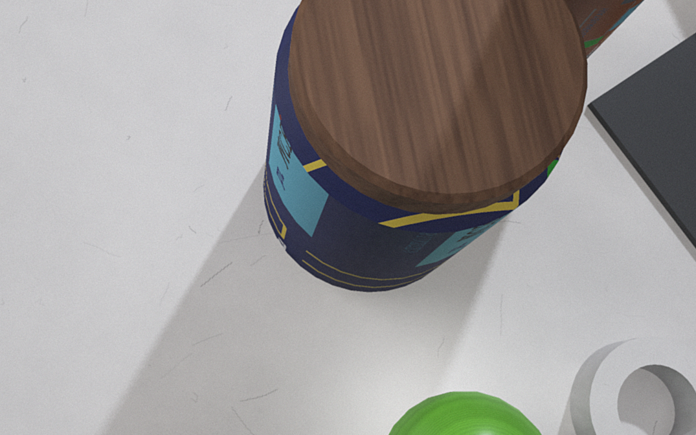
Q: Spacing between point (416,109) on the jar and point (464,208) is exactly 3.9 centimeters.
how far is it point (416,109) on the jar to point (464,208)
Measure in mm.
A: I get 39mm.
